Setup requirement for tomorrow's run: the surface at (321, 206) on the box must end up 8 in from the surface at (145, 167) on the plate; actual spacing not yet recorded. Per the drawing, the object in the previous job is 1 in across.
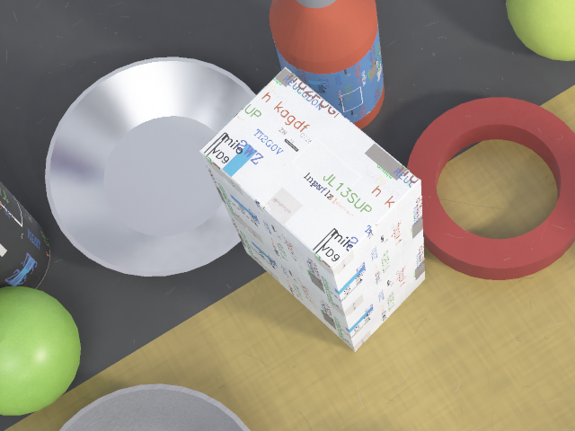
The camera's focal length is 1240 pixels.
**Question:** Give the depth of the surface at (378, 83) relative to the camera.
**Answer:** approx. 30.7 in

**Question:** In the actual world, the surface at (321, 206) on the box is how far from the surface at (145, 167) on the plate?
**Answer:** approx. 9 in

